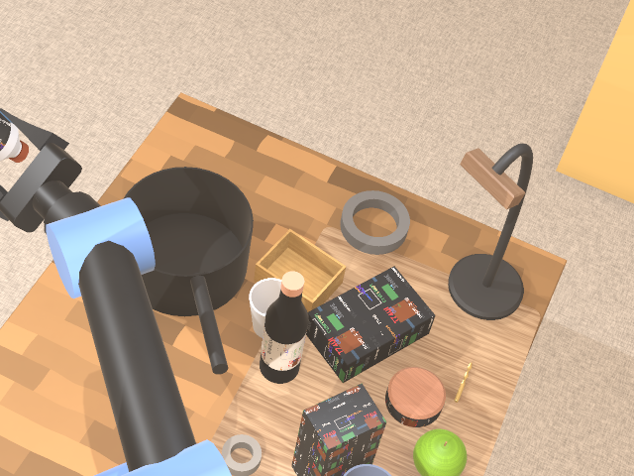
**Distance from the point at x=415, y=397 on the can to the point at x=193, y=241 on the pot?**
43.3 centimetres

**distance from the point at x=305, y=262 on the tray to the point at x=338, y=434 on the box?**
41.5 centimetres

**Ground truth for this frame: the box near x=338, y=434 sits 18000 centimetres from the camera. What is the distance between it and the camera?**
About 146.4 centimetres, going by the photo. Is 18000 centimetres a typo?

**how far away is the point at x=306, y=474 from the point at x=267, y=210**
48.1 centimetres

